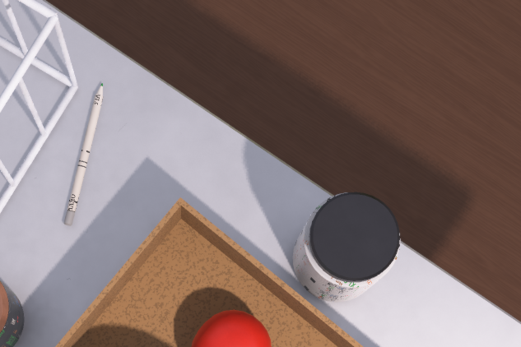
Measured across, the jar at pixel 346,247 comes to 0.07 metres.
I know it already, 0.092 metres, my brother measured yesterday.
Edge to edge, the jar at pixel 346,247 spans 0.092 metres.
